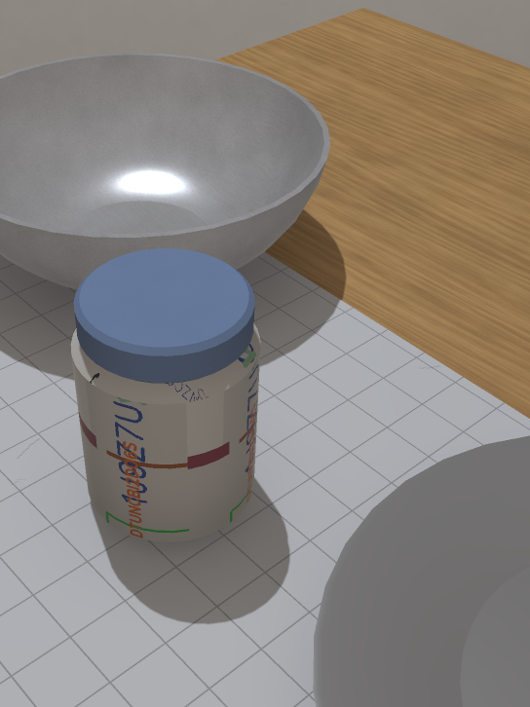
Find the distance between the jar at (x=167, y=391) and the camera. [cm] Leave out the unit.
30.8
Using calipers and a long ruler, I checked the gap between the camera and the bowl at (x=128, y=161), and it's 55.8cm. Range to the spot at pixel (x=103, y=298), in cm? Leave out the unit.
31.7
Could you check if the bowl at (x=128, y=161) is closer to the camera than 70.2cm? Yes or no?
Yes
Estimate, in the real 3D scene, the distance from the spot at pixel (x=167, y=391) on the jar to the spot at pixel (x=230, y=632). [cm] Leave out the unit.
9
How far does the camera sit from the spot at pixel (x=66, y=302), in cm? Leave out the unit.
47.5
